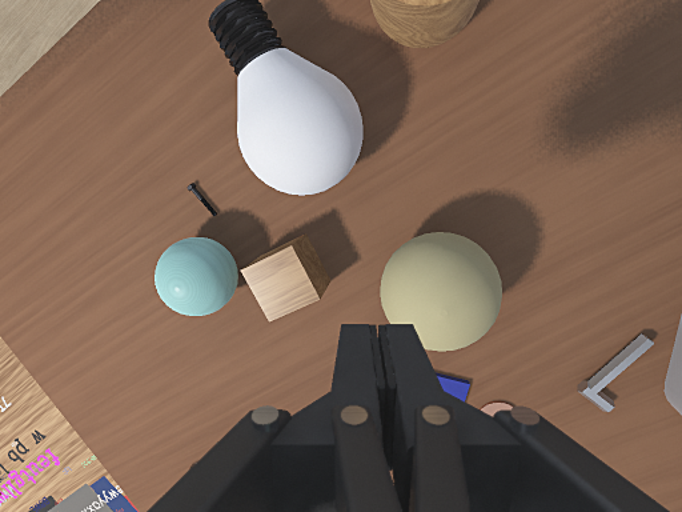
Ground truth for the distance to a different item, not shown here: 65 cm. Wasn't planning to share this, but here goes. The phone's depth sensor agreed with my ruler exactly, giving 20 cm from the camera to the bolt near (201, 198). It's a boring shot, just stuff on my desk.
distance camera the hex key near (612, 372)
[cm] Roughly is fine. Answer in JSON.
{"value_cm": 19}
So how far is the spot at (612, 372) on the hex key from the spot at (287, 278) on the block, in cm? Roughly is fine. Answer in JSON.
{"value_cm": 15}
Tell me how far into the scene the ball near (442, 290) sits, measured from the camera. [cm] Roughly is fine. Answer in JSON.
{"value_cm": 15}
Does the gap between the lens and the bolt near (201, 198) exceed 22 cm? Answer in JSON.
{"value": false}
